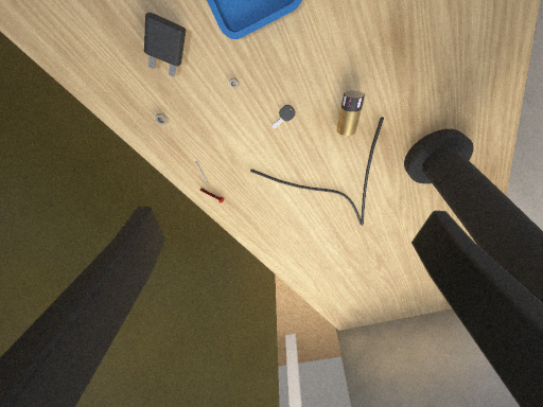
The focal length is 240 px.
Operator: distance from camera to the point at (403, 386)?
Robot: approx. 0.759 m
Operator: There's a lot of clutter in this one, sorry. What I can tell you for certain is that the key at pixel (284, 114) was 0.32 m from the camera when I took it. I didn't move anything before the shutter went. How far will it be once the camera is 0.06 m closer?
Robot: 0.26 m
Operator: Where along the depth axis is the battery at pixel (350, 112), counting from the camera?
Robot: approx. 0.297 m
